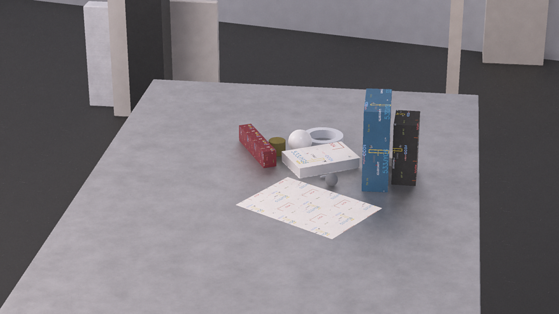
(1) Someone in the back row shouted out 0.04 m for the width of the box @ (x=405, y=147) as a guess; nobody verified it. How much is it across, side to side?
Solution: 0.06 m or so.
